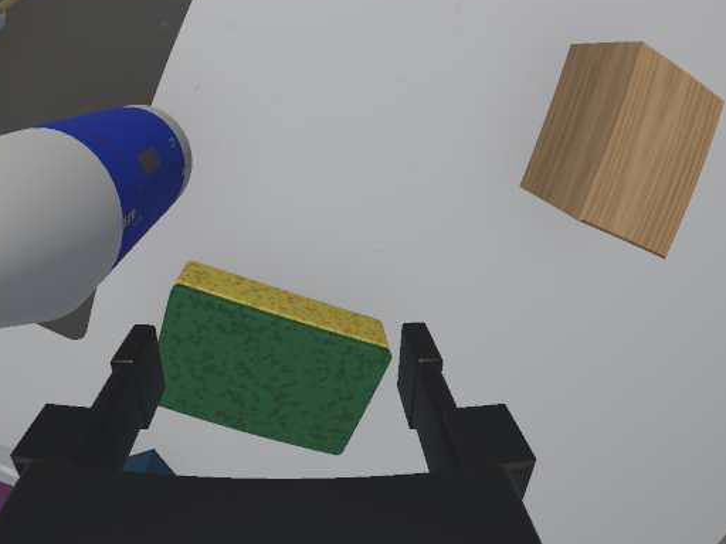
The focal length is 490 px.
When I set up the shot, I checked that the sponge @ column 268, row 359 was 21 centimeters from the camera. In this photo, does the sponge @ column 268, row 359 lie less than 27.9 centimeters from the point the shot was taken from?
Yes
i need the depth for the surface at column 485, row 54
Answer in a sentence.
In camera coordinates, the surface at column 485, row 54 has a depth of 20.3 centimeters.
